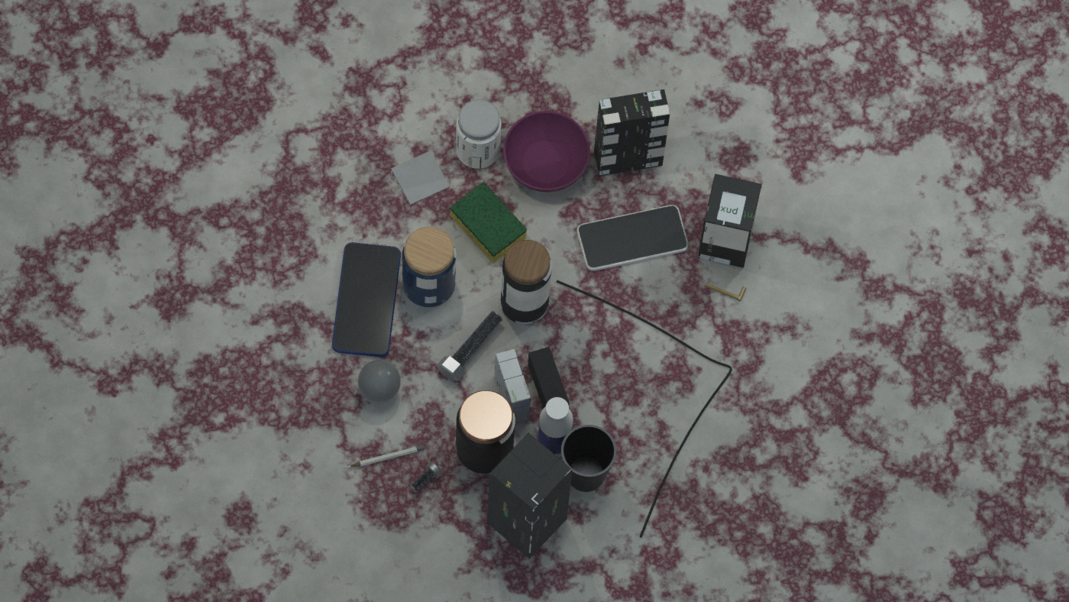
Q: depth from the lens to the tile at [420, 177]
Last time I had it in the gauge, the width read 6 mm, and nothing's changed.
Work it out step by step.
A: 6 mm can't be right, so I'll go by the picture.
Actual size ≈ 5.8 cm
Edges: (400, 186), (439, 168)
Apparent size = √((439 - 400)² + (186 - 168)²) = 43 px
Focal length ≈ 3900 px
Depth = focal length × actual size / apparent size = 3900 × 5.8 / 43 = 526.0 cm
